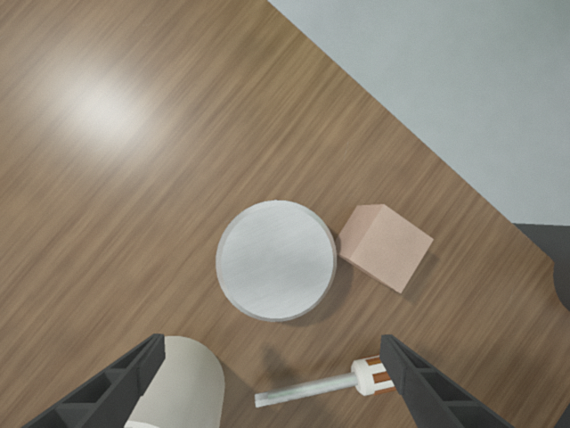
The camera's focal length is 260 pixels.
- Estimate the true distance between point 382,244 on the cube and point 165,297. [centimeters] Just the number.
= 16.7
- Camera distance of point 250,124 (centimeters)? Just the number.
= 20.7
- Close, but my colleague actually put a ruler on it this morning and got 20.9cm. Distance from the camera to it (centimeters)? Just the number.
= 20.9
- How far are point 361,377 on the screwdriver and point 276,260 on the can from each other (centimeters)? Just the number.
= 11.8
